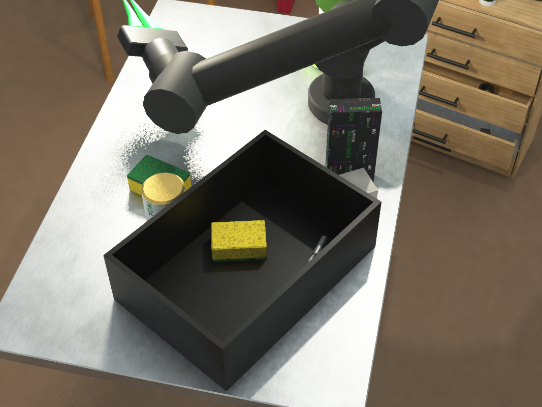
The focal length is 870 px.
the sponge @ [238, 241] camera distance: 1.49m
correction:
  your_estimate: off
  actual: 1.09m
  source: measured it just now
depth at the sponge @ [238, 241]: 1.09m
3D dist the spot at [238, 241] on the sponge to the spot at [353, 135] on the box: 0.2m
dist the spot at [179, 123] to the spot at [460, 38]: 0.89m
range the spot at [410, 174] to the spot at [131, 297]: 1.14m
